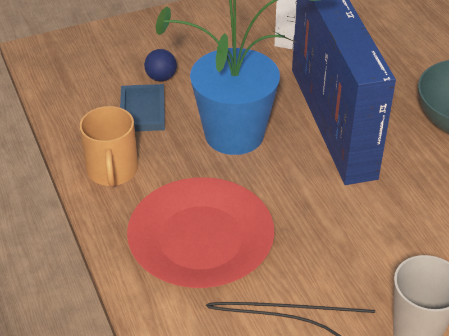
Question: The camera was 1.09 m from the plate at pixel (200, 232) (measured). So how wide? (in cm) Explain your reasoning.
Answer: Depth = 109.0 cm (your figure)
Edges: (127, 232), (274, 232)
Apparent size = 274 − 127 = 147 px
Focal length ≈ 880 px
Real size = depth × apparent size / focal length = 109.0 × 147 / 880 = 18.2 cm
